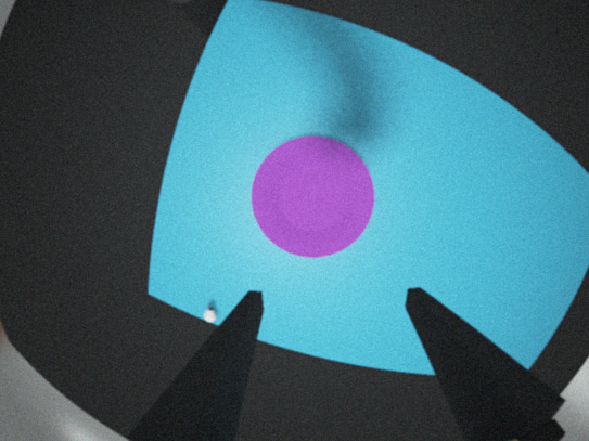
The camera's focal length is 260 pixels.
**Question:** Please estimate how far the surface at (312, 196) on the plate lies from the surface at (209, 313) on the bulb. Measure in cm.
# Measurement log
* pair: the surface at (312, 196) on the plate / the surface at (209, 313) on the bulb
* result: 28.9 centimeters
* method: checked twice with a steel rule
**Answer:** 28.9 centimeters.

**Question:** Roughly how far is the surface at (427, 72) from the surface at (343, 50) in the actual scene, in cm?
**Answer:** About 14.5 centimeters.

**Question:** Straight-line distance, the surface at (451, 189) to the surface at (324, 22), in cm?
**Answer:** About 35.3 centimeters.

